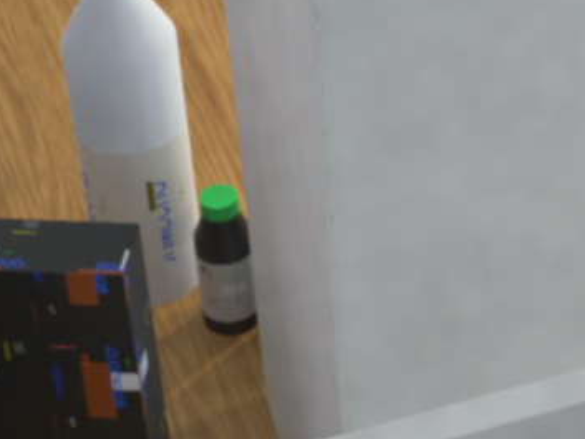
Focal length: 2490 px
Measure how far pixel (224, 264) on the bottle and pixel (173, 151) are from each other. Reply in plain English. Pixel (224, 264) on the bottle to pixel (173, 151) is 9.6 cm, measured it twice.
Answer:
I'll go with the given 9.6 cm.
